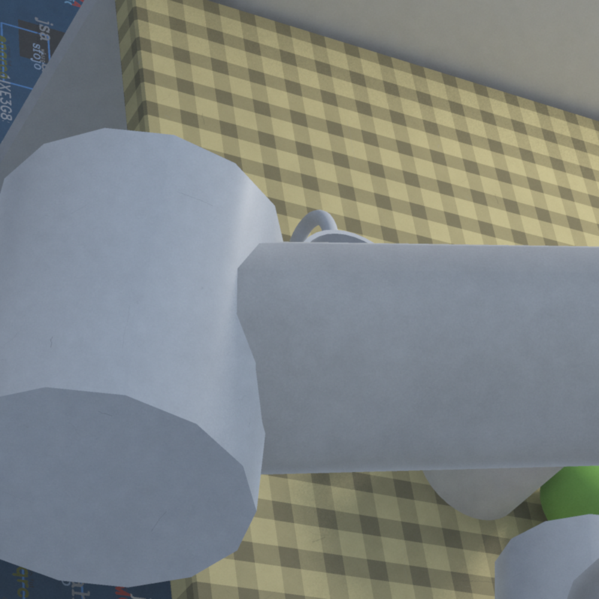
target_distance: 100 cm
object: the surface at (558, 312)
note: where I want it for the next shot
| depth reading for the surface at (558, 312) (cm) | 54 |
